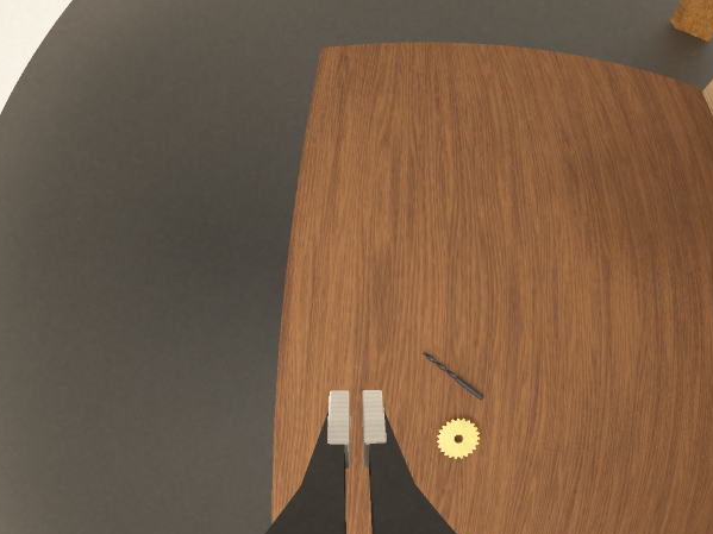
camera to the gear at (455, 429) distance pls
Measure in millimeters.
317 mm
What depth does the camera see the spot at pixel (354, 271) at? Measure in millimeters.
380 mm
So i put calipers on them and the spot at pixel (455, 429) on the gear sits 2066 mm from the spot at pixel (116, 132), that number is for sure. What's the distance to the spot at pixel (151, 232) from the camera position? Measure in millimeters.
1296 mm
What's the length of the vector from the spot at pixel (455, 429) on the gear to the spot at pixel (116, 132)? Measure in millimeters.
2066 mm
